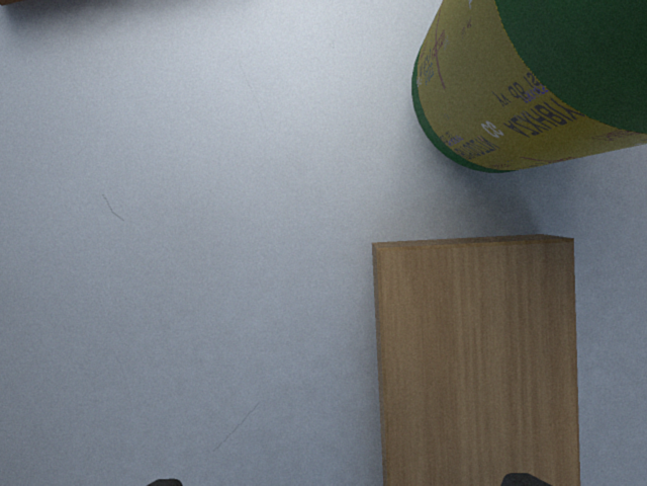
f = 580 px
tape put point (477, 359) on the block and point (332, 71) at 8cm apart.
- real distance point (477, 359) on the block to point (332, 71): 8cm
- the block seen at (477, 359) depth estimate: 13cm
